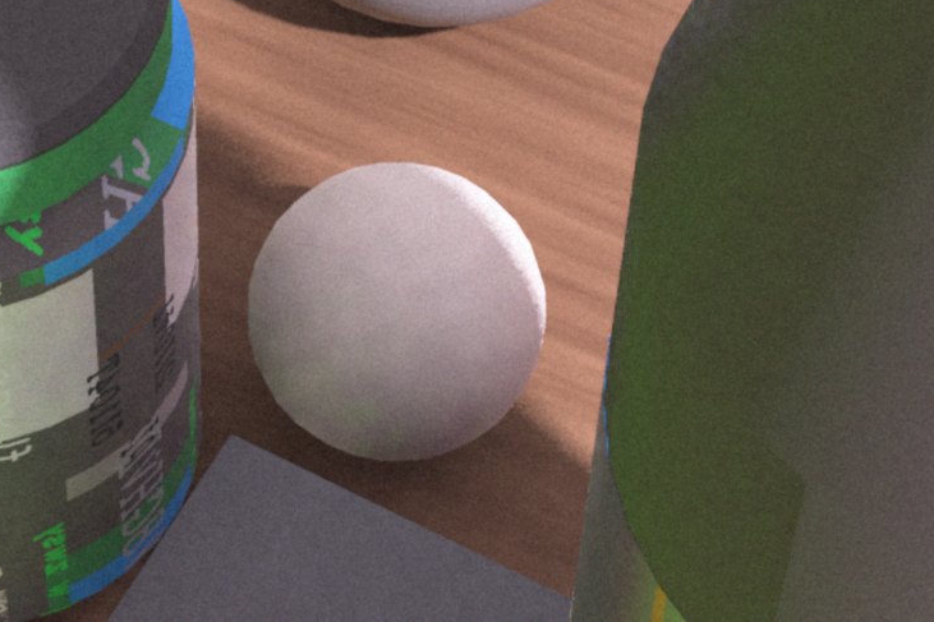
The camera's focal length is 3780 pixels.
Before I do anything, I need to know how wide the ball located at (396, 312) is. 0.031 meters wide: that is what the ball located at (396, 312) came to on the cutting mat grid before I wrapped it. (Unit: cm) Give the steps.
Real size = 3.1 cm, as given
Answer: 3.1 cm
